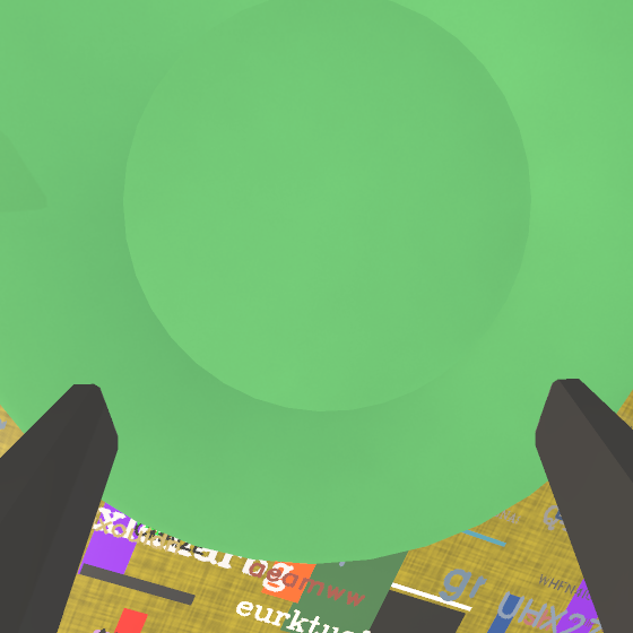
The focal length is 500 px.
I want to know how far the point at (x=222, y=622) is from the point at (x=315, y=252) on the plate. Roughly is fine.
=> 13 centimeters
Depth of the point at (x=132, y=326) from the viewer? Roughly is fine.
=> 14 centimeters
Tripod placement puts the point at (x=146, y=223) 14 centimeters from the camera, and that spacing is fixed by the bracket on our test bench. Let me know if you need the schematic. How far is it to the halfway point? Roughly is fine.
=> 7 centimeters
